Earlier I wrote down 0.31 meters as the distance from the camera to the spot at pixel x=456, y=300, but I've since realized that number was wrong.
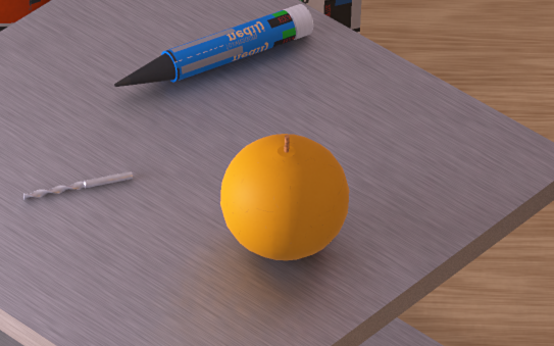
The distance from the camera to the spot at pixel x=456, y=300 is 2.19 meters.
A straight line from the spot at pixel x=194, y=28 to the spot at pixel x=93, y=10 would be 0.06 meters long.
